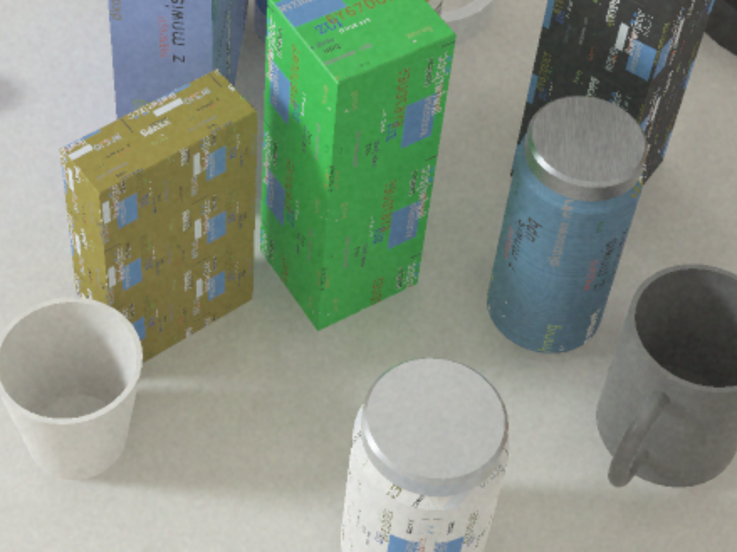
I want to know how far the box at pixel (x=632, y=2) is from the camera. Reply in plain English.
The depth at the box at pixel (x=632, y=2) is 0.858 m.
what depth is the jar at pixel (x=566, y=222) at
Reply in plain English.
The distance from the camera to the jar at pixel (x=566, y=222) is 0.833 m.
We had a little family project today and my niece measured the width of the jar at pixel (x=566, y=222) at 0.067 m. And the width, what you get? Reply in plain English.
Edge to edge, the jar at pixel (x=566, y=222) spans 0.067 m.
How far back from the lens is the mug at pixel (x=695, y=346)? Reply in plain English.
In camera coordinates, the mug at pixel (x=695, y=346) has a depth of 0.941 m.
